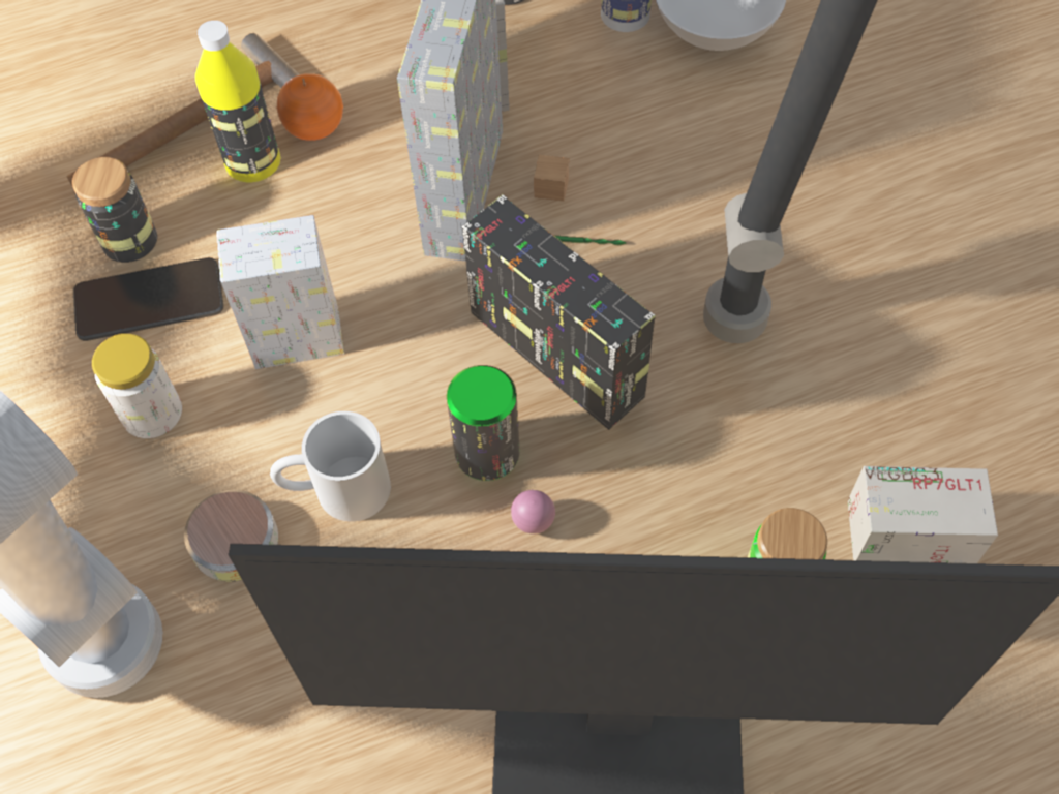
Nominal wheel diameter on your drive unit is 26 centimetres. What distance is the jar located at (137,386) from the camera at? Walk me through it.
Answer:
True span ≈ 5.9 cm
Edges: (109, 400), (165, 371)
Span in pixels = √((165 - 109)² + (400 - 371)²) = 63 px
Focal length ≈ 1270 px
Depth = focal length × true span / span in pixels = 1270 × 5.9 / 63 = 118.9 cm
